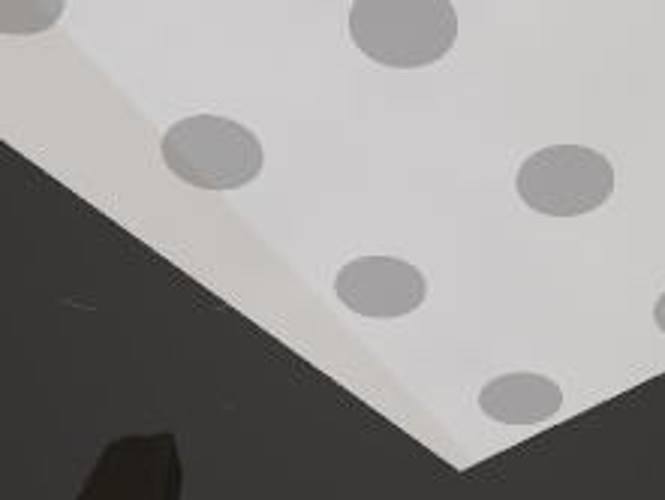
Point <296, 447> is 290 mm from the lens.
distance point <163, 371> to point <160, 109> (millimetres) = 66
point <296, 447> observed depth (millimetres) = 290
